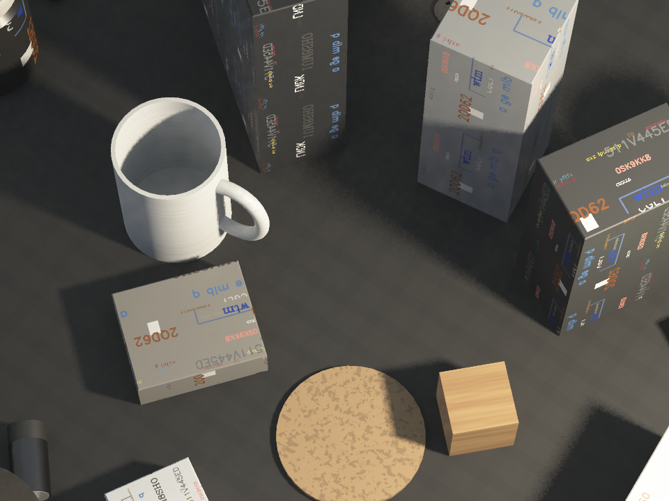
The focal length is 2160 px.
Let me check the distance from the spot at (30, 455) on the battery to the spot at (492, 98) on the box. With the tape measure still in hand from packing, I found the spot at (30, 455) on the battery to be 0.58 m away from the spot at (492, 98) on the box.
0.58 m.

